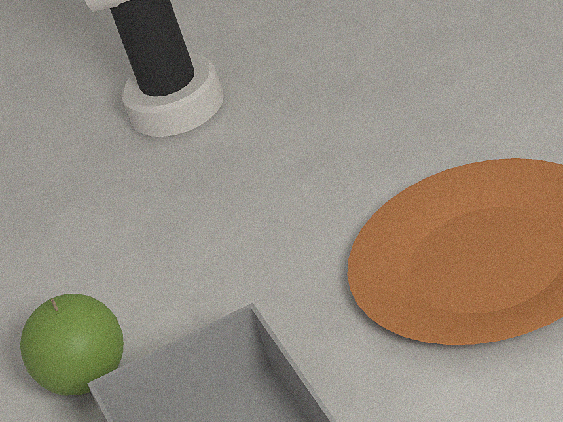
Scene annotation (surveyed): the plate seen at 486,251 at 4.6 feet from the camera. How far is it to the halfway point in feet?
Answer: That comes to 2.3 feet.
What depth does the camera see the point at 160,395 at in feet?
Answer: 4.4 feet from the camera.
